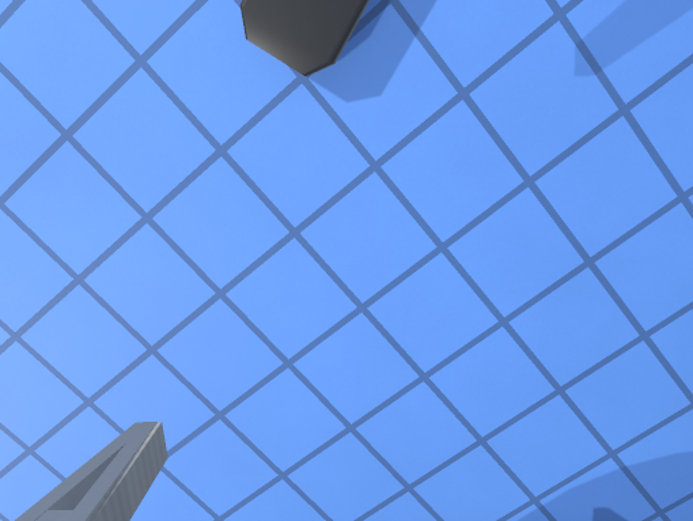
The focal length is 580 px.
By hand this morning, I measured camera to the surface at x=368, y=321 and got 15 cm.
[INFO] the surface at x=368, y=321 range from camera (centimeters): 15
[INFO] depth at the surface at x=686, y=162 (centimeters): 13
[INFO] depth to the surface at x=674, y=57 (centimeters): 12
